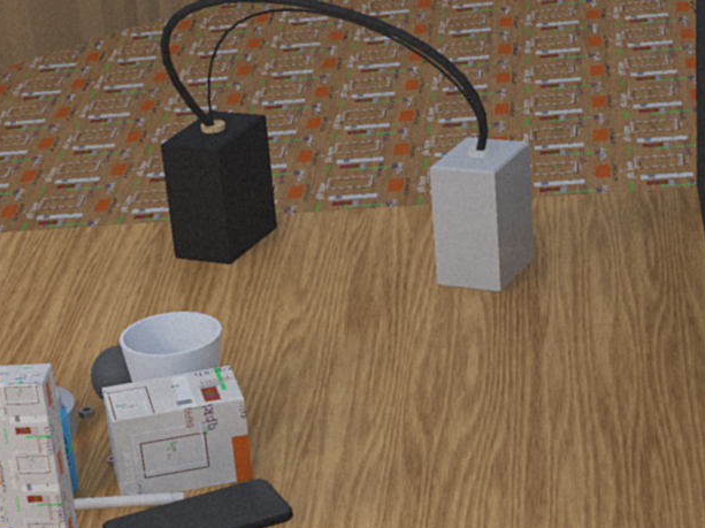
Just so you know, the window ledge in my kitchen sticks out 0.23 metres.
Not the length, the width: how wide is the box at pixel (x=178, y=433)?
0.11 metres
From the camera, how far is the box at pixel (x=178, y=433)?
1.83 metres
